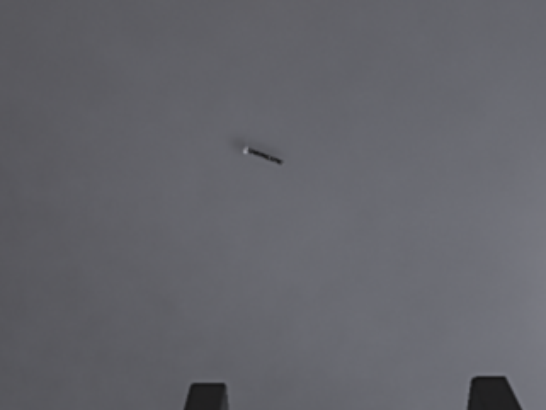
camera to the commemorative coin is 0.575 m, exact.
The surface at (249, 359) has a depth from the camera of 0.369 m.
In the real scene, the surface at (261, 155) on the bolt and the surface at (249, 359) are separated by 0.139 m, point to point.
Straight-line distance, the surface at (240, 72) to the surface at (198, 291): 0.135 m.
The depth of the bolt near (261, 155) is 0.316 m.
